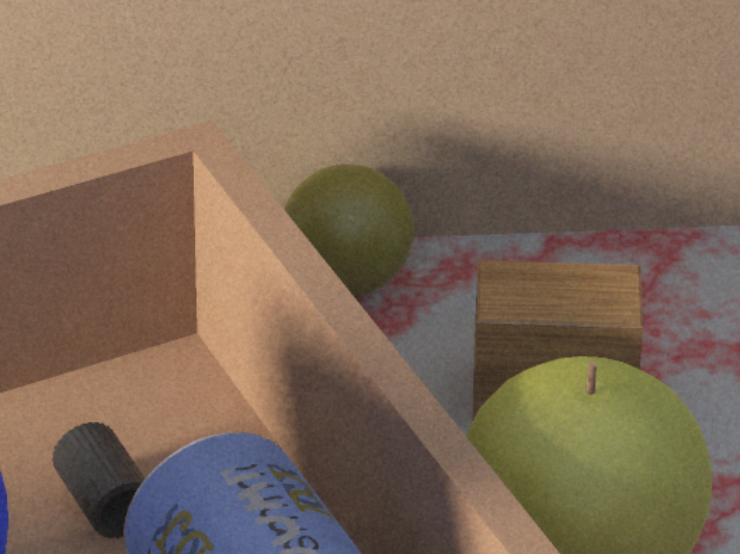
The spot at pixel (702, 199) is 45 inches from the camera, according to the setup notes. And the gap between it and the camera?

The spot at pixel (702, 199) has a depth from the camera of 45 inches.

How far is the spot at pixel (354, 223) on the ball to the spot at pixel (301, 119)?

Taking depth into account, the spot at pixel (354, 223) on the ball and the spot at pixel (301, 119) are 1.7 inches apart.

